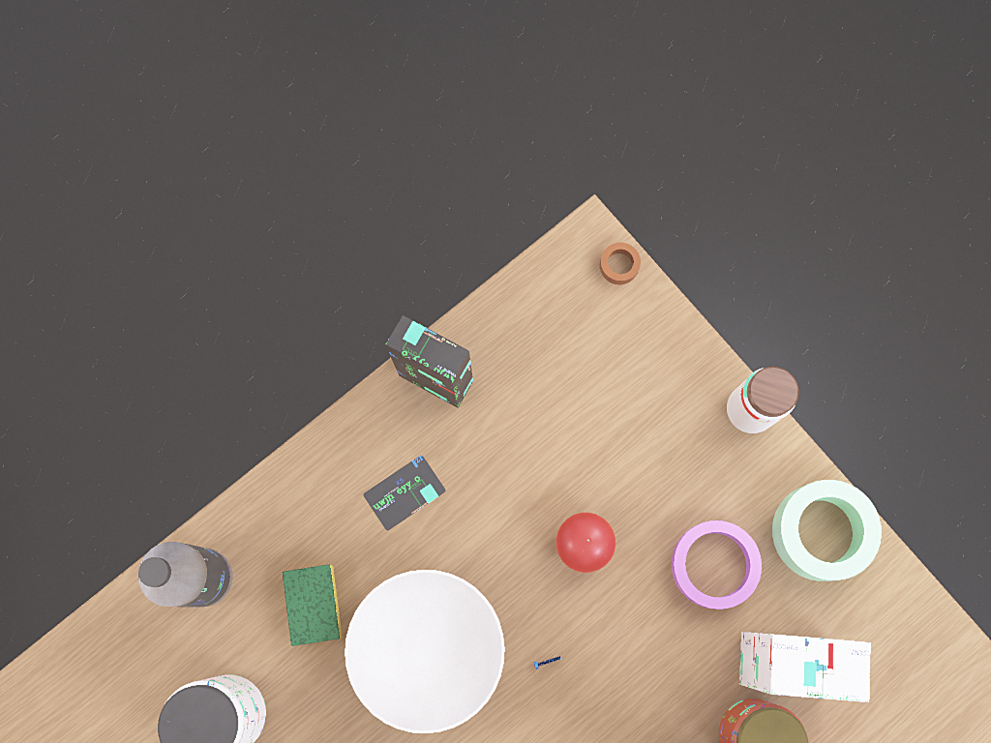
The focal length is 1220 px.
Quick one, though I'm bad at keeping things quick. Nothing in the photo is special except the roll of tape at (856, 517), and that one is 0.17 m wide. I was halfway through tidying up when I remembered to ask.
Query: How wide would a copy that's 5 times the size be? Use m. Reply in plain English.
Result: It works out to 0.85 m.
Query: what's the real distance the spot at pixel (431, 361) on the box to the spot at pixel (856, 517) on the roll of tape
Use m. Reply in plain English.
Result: The Euclidean distance from the spot at pixel (431, 361) on the box to the spot at pixel (856, 517) on the roll of tape measures 0.74 m.
